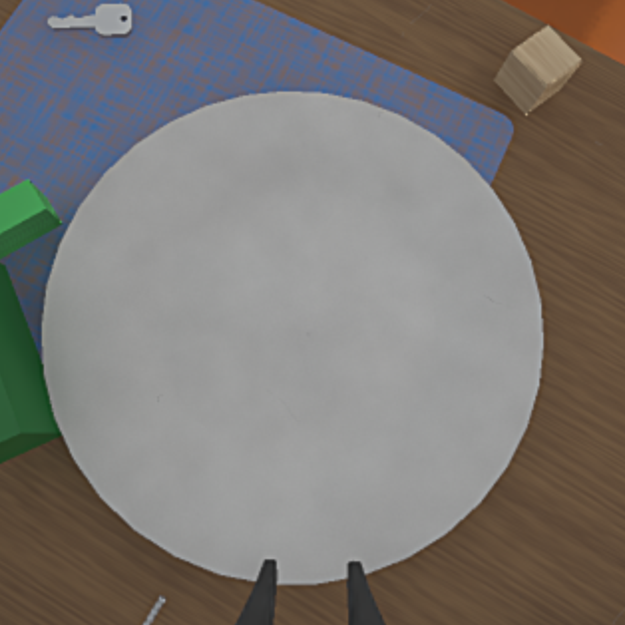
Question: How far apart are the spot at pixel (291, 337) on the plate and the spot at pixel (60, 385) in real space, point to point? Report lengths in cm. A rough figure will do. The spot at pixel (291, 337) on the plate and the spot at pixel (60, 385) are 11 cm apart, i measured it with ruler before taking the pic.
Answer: 11 cm

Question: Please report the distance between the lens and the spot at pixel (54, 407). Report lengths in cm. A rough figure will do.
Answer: Approx. 26 cm

